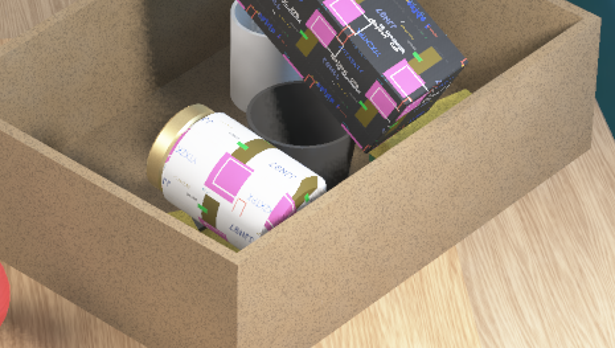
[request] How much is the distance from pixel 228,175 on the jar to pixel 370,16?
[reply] Approx. 0.5 feet.
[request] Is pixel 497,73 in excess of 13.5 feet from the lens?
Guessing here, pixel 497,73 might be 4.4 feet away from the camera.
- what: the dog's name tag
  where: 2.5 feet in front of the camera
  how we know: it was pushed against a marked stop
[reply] No.
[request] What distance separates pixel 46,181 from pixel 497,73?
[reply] Approx. 1.3 feet.
